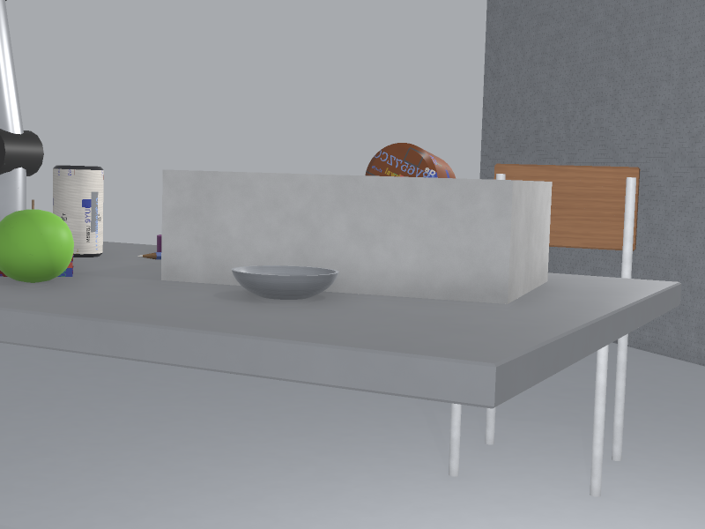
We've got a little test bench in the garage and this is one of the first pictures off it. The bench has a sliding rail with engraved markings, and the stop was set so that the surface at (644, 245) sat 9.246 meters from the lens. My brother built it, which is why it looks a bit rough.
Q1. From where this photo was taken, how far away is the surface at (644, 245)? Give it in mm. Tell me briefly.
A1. Using the given value, 9246 mm.

